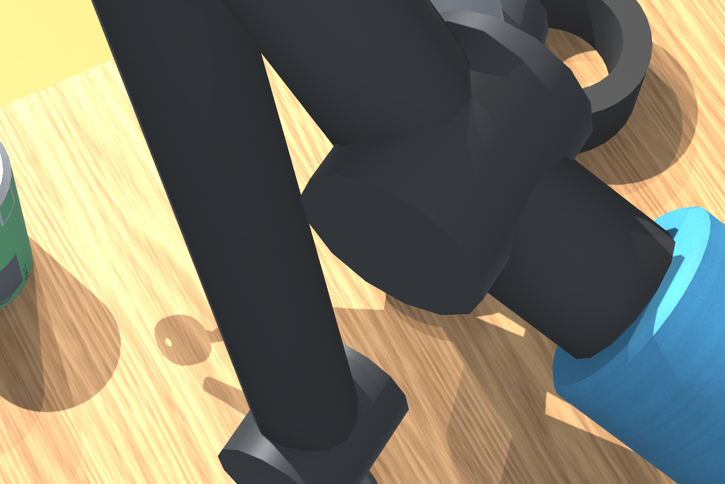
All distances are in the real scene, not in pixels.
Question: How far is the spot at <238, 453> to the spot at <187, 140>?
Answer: 24.4 cm

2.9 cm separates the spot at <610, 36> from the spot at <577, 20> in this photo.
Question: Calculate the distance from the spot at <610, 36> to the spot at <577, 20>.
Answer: 2.9 cm

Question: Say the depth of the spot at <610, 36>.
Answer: 114.4 cm

